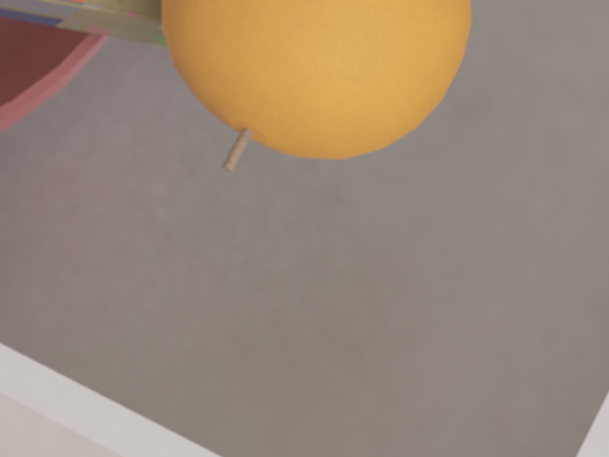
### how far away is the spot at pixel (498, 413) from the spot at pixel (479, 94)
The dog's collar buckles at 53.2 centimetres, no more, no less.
9.3 centimetres

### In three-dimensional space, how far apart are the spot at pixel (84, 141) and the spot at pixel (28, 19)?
7 centimetres

